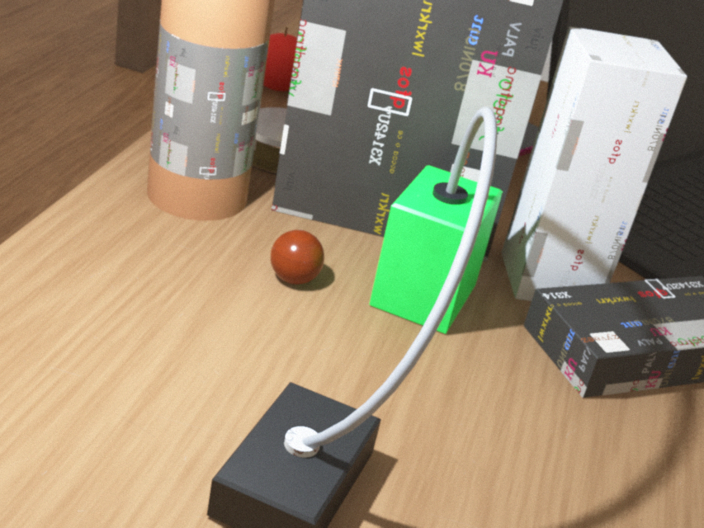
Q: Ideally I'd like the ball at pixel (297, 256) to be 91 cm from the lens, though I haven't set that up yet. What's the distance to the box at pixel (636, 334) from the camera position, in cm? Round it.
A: 76 cm
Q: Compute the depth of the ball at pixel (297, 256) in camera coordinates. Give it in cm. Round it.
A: 78 cm
